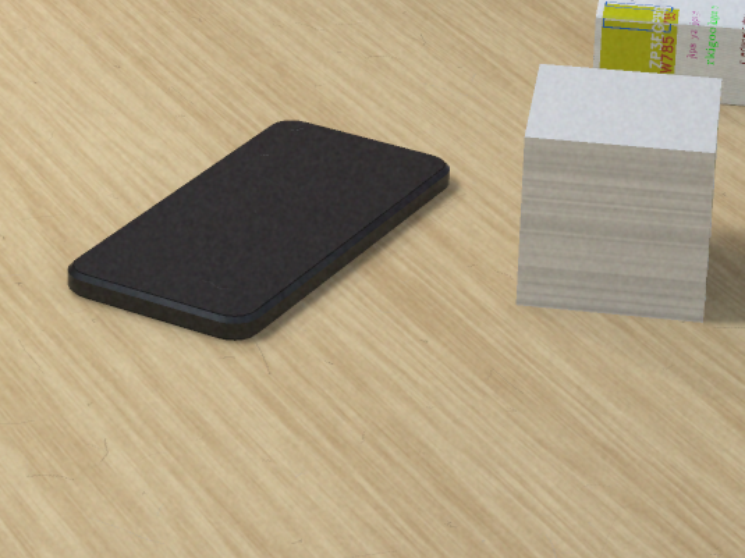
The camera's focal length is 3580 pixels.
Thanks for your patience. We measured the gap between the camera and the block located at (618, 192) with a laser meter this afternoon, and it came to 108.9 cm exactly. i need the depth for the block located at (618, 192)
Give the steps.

Distance from the camera = 108.9 cm, as given
No estimate is needed, so the answer is 108.9 cm.
